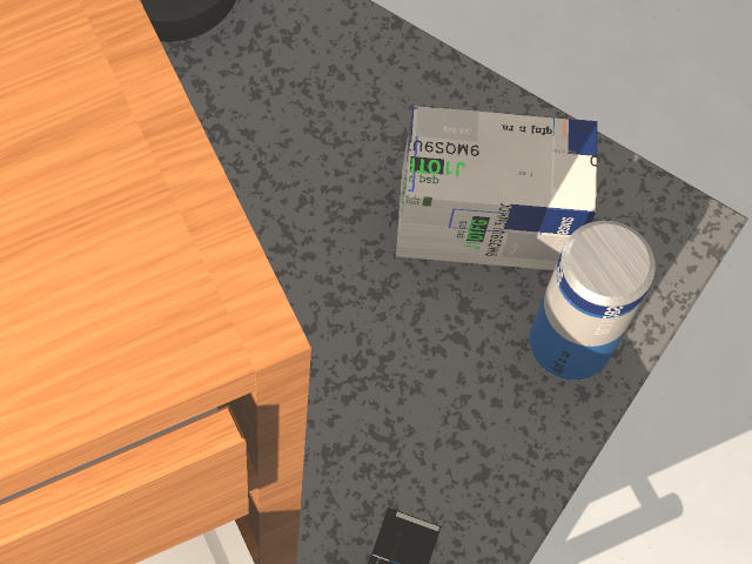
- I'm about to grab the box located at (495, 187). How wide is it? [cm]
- 11.5 cm
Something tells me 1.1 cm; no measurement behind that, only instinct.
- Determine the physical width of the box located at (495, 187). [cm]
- 11.5 cm
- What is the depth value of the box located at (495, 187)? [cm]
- 101.2 cm
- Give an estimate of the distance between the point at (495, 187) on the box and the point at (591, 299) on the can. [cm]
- 10.6 cm
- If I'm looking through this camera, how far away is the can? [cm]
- 94.1 cm
